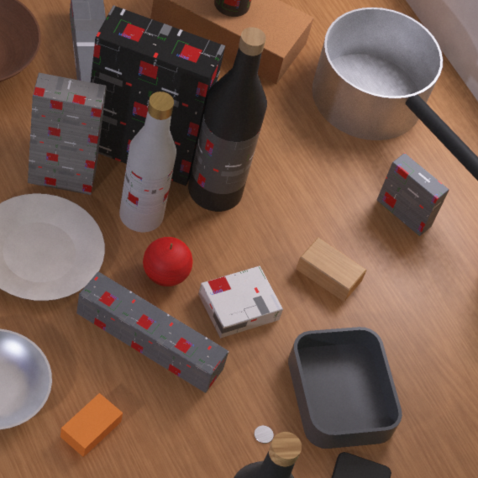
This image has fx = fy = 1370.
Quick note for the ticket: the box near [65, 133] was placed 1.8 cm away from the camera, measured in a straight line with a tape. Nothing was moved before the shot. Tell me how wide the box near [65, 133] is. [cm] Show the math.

1.8 cm can't be right, so I'll go by the picture.
Distance from the camera ~ 175.7 cm
Edges: (31, 129), (99, 138)
Apparent span = sqrt((99 - 31)**2 + (138 - 129)**2) = 69 px
Actual span = distance from the camera * apparent span / focal length = 175.7 * 69 / 1370 = 8.8 cm
